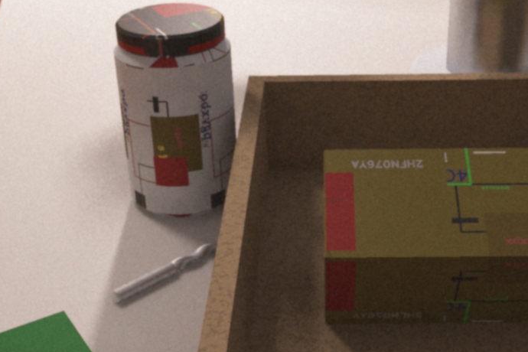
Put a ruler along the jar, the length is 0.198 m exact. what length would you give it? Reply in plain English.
The true length of the jar, not its pixel size, is 0.198 m.

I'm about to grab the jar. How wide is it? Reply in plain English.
For the jar, the width is 0.102 m.

